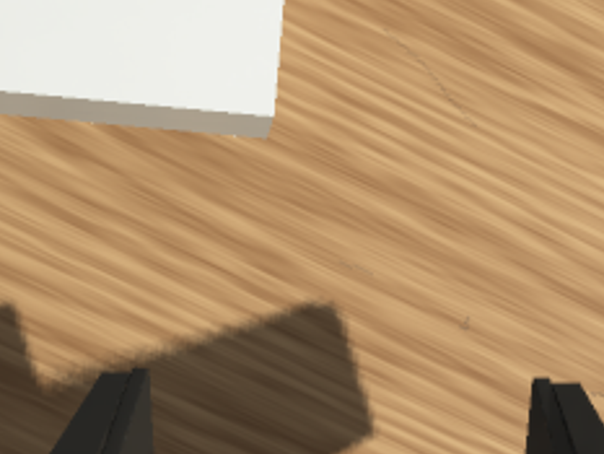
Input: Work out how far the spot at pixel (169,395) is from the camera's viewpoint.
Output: The spot at pixel (169,395) sits about 5.9 inches away.
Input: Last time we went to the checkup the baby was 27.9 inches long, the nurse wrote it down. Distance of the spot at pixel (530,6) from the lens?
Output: 6.1 inches from the camera.
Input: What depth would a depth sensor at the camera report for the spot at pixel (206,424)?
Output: Its depth is about 5.9 inches.
